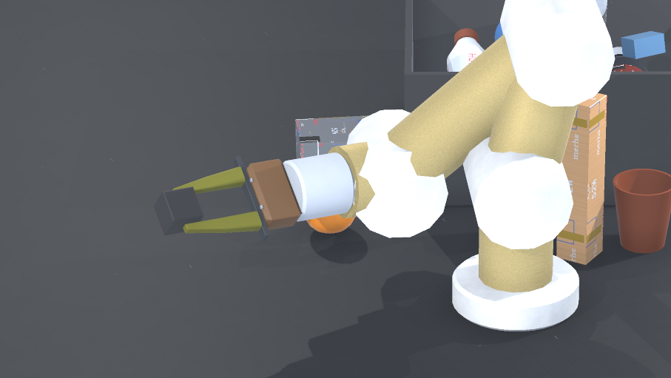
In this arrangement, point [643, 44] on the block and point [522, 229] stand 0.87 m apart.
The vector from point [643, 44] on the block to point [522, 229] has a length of 0.87 m.
